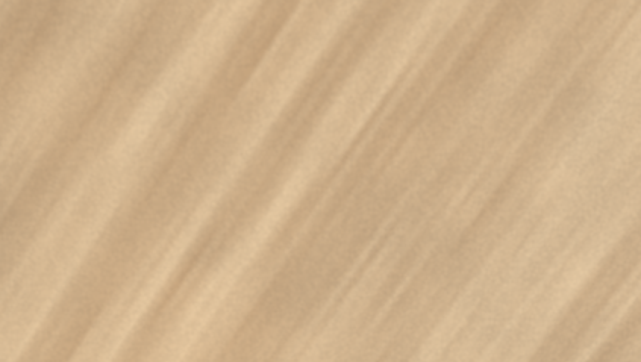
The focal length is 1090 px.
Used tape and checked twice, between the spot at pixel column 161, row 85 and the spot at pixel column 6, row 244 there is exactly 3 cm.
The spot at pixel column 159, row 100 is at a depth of 14 cm.
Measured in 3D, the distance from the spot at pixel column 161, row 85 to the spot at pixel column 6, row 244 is 3 cm.
